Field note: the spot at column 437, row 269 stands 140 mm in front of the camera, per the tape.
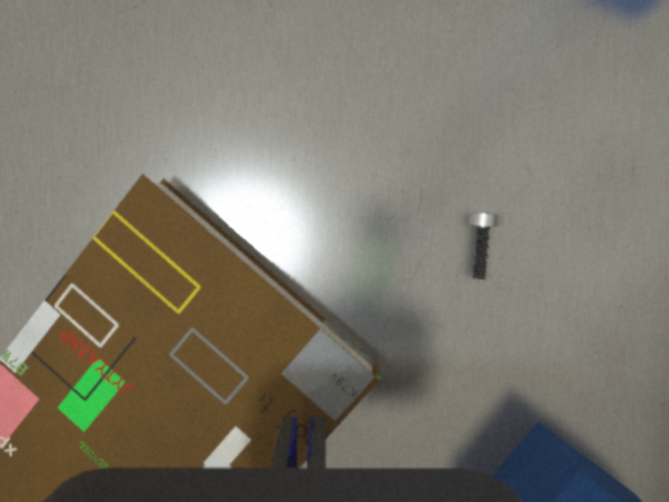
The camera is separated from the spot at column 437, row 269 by 140 mm.
